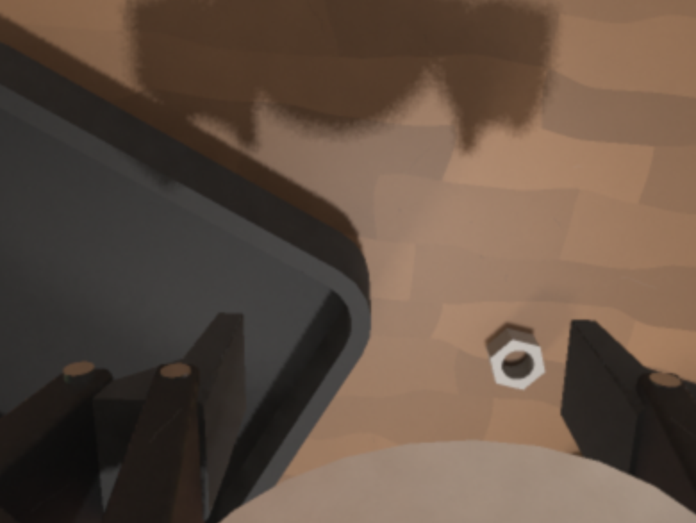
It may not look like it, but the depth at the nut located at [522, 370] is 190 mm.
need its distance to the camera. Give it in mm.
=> 190 mm
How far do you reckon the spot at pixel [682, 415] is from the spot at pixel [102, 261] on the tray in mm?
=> 153 mm
